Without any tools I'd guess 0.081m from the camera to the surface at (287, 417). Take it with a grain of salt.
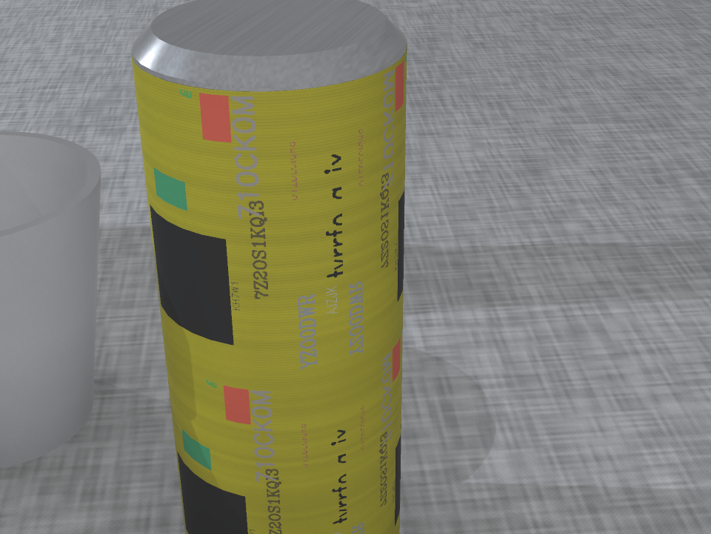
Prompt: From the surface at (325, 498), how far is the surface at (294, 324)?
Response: 0.045m

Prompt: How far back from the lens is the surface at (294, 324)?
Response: 0.206m

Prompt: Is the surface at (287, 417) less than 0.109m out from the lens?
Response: No

